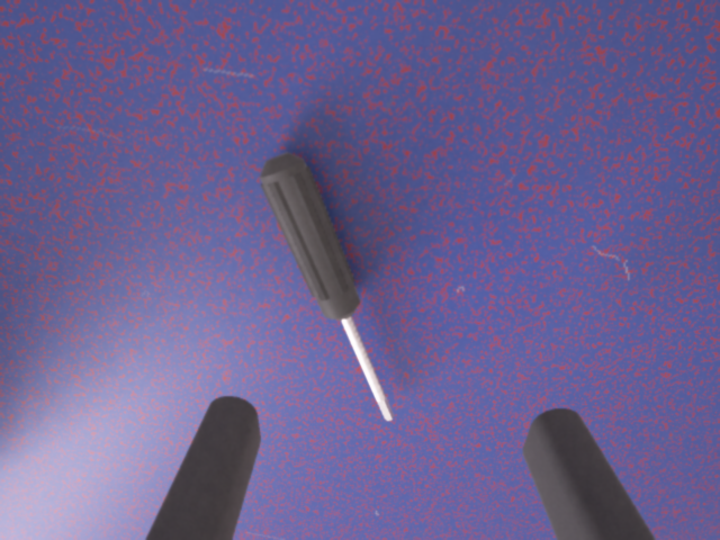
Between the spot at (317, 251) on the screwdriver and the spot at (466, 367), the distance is 7.2 cm.
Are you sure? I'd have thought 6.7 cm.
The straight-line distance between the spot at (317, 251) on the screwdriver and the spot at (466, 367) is 7.2 cm.
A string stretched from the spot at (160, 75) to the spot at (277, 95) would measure 2.9 cm.
